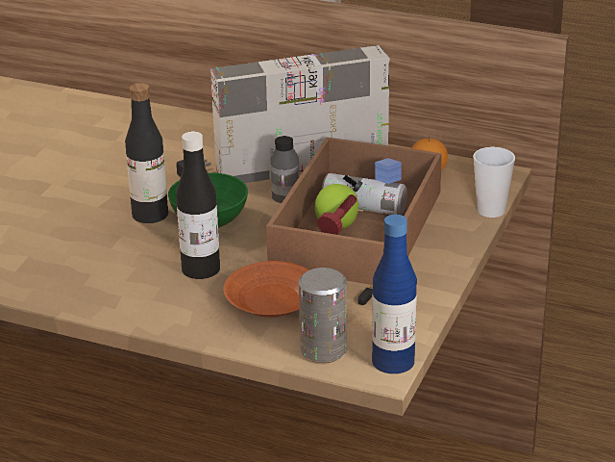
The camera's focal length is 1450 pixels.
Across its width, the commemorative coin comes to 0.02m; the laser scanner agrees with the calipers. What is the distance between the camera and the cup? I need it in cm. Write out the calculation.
Real size ≈ 11.3 cm
Endpoints: (494, 147), (494, 217)
Apparent size = 217 - 147 = 70 px
Depth = focal length · real size / apparent size = 1450 · 11.3 / 70 = 234.1 cm
